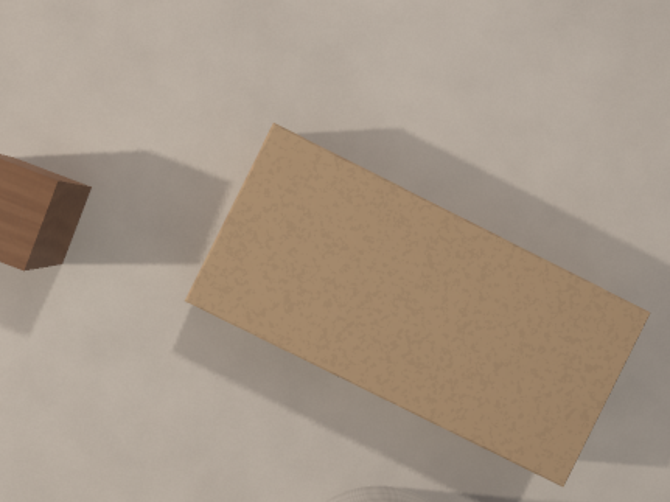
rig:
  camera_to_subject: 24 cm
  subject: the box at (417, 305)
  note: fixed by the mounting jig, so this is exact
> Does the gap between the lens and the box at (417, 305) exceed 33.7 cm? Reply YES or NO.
NO
